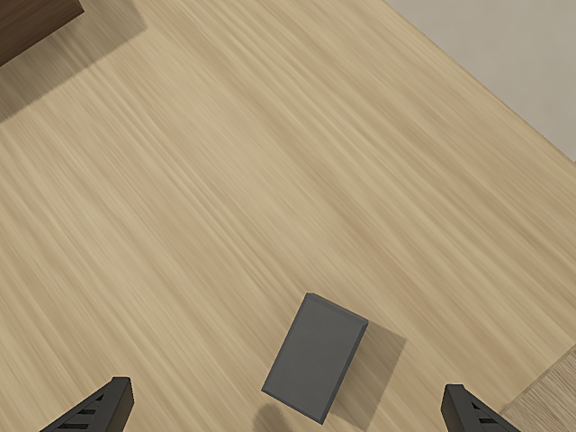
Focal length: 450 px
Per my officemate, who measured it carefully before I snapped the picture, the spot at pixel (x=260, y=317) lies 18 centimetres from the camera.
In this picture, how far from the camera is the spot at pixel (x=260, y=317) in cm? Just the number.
18
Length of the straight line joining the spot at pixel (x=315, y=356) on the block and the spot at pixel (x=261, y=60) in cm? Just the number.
12.7
